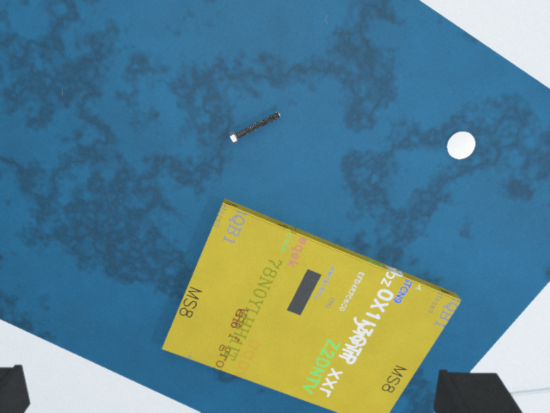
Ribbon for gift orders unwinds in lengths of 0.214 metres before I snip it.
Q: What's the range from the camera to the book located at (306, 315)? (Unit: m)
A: Approximately 0.362 metres.
